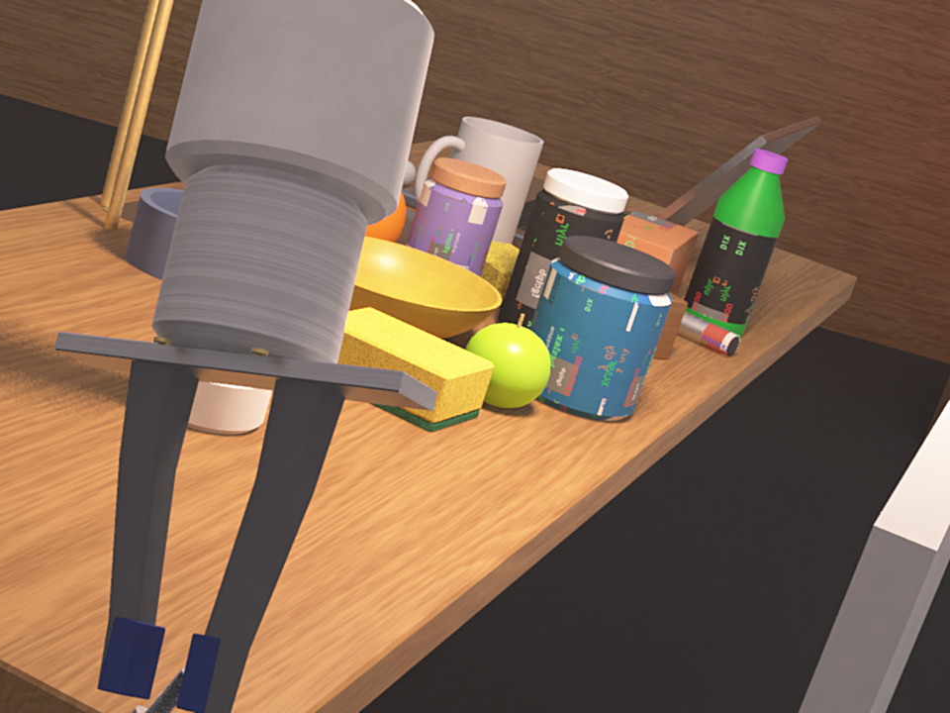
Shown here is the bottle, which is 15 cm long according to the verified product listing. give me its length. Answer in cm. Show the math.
True span: about 15.0 cm (as stated)
So the length is 15.0 cm.
